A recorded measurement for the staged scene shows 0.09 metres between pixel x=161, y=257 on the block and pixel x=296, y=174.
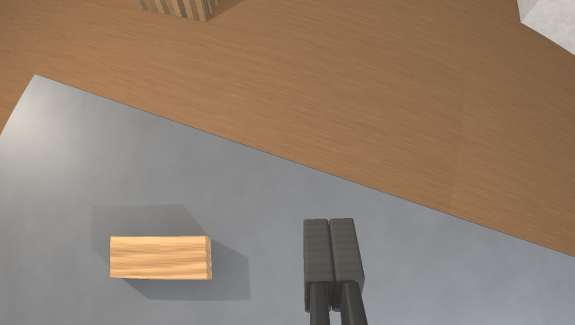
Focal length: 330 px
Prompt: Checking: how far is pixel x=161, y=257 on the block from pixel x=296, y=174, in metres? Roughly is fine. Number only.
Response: 0.09

